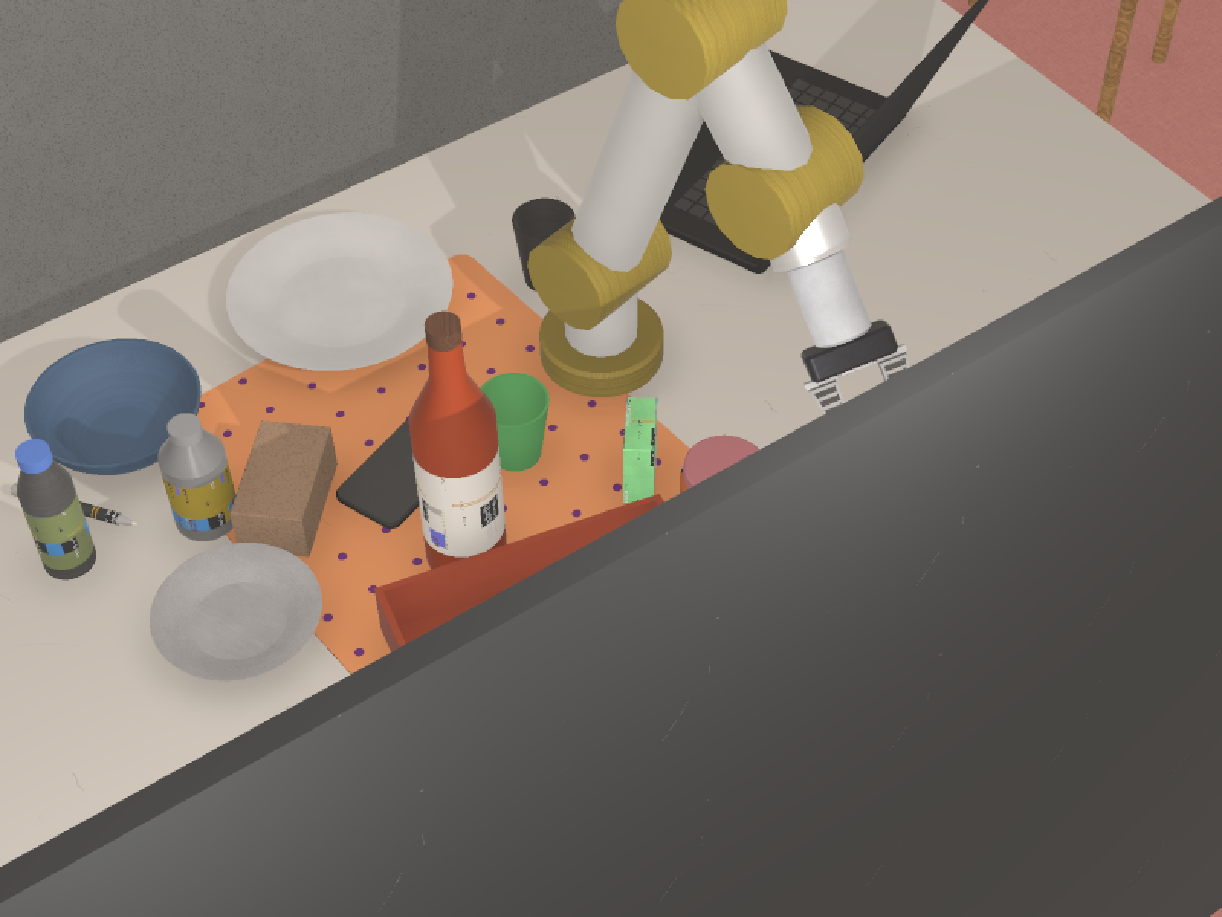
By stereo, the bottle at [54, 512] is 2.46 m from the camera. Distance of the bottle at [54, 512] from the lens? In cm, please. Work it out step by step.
Distance ≈ 246.0 cm, as given
No estimate is needed, so the answer is 246.0 cm.
